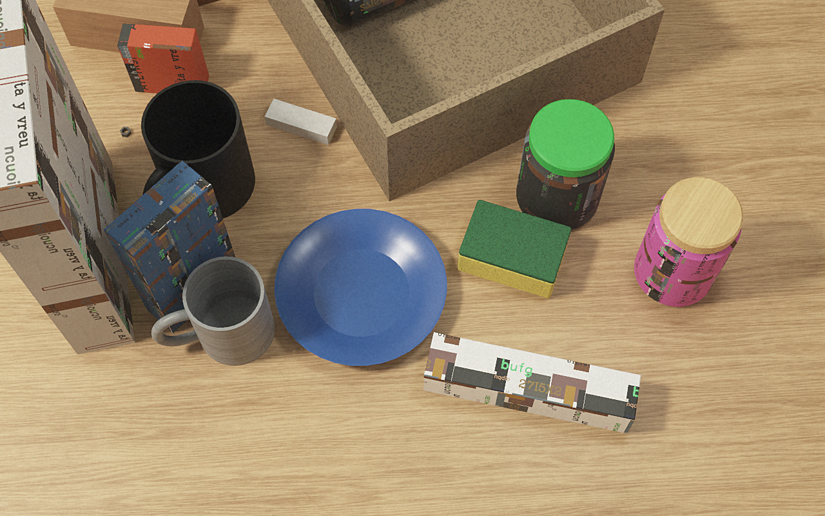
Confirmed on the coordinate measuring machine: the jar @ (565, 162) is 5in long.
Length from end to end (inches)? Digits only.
5
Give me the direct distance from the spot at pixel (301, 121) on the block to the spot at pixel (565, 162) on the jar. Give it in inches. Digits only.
12.3
